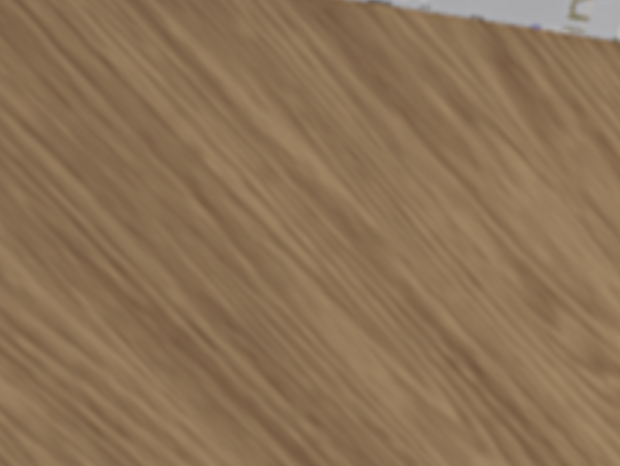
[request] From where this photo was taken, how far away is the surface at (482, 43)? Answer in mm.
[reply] I'd say 421 millimeters.
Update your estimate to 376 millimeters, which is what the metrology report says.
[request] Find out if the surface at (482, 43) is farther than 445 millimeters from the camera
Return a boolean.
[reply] False
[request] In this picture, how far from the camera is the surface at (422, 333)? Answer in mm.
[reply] The depth is 408 millimeters.
